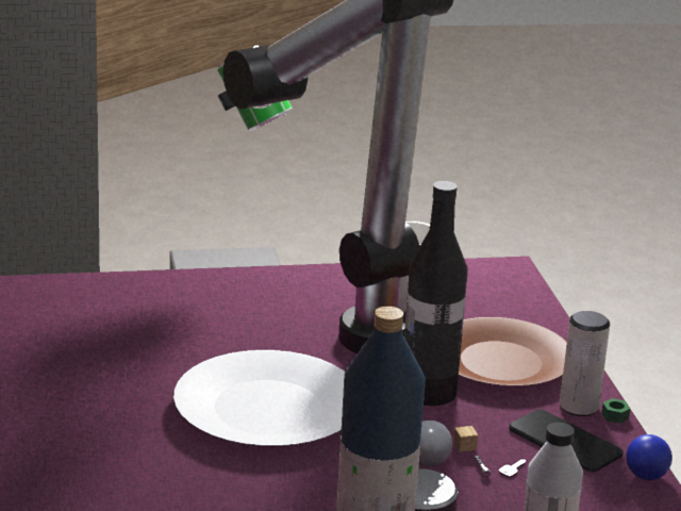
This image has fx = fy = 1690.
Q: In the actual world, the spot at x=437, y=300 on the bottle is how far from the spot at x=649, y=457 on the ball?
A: About 0.33 m, straight-line.
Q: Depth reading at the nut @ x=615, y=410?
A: Close to 2.22 m.
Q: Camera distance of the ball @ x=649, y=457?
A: Roughly 2.06 m.
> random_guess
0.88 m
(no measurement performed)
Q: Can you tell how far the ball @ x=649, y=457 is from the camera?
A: The depth is 2.06 m.
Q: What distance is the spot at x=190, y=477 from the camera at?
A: 2.05 m from the camera.
